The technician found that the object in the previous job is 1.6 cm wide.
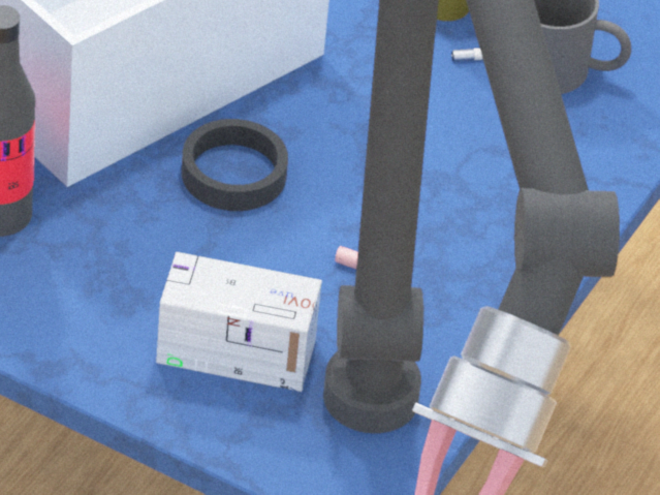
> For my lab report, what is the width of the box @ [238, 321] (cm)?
13 cm.
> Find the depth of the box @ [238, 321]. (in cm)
310 cm.
